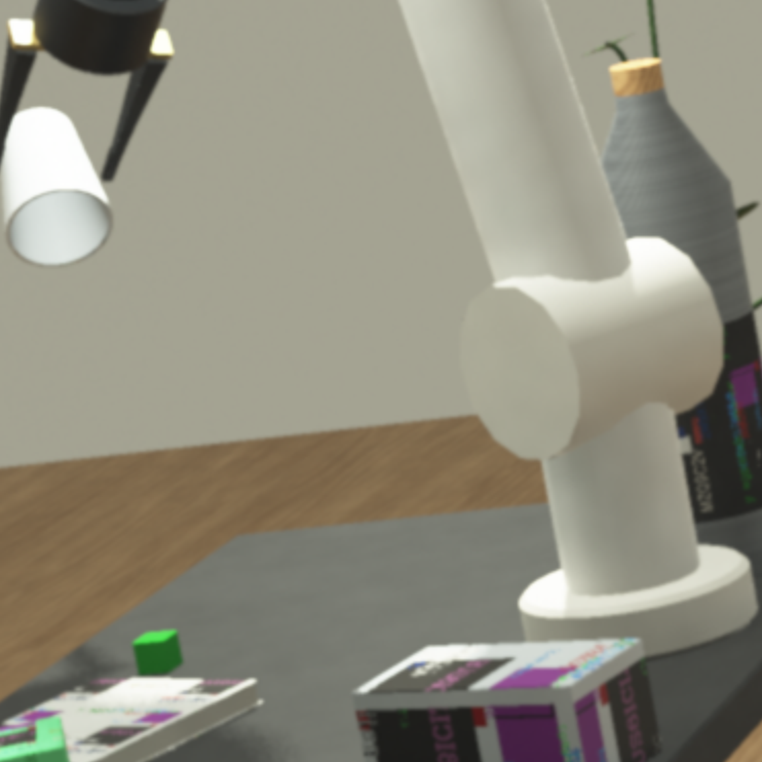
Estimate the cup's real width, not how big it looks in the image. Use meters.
Maybe 0.06 metres.

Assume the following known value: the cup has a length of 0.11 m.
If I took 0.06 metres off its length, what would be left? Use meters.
That would be 0.05 metres.

